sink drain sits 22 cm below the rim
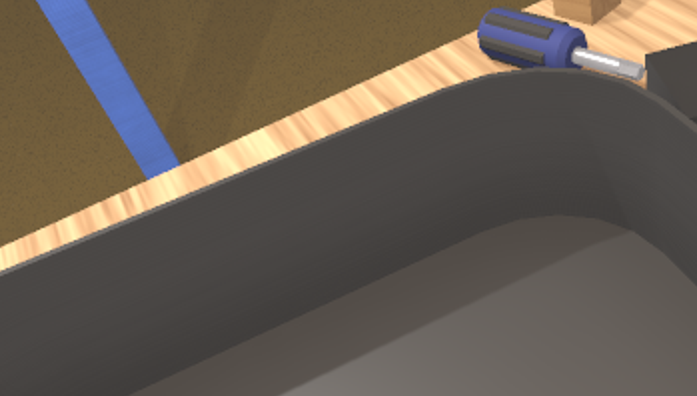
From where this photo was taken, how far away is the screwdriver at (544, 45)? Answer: 35.8 cm
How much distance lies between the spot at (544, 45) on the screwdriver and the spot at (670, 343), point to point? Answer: 16.8 cm
